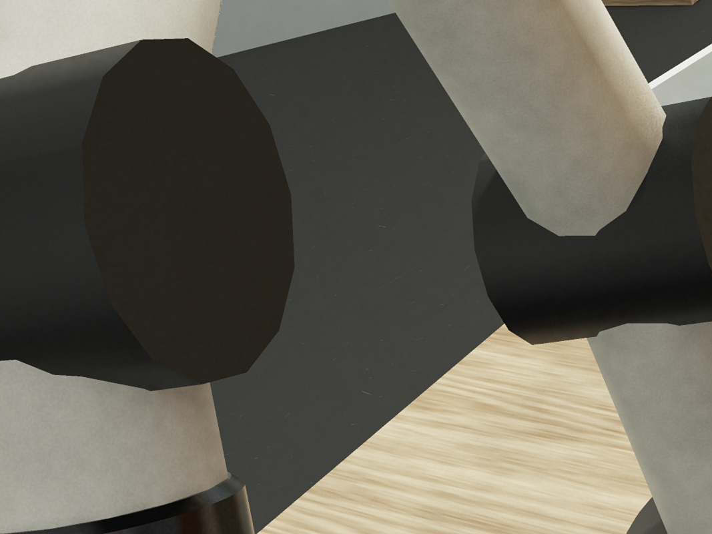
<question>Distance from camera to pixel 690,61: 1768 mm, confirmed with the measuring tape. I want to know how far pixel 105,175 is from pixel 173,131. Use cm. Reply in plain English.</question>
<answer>It comes to 4.3 cm.</answer>
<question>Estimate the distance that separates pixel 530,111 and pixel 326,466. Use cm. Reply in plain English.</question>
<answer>Straight line: 278.7 cm.</answer>
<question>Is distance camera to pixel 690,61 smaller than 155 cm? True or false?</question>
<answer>false</answer>
